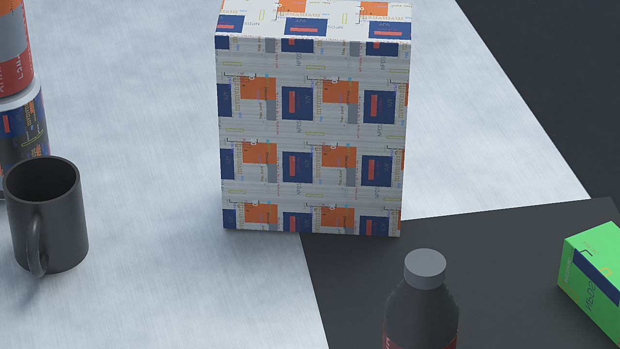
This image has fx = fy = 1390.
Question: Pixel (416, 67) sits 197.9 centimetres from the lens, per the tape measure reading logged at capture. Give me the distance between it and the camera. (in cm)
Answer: 197.9 cm, going by the figure you gave.

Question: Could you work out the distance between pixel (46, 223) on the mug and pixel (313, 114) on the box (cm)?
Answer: Straight line: 33 cm.

